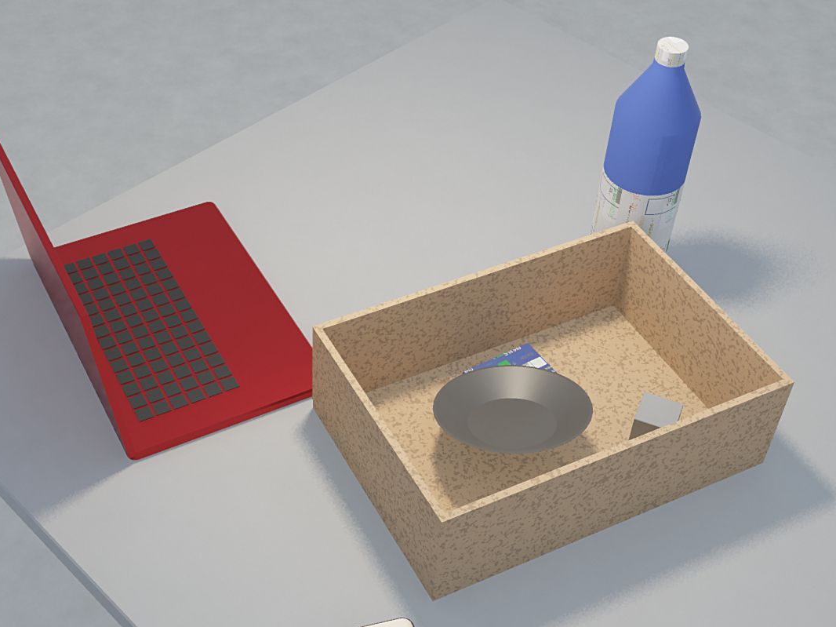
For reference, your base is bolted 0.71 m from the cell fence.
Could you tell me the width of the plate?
0.15 m.
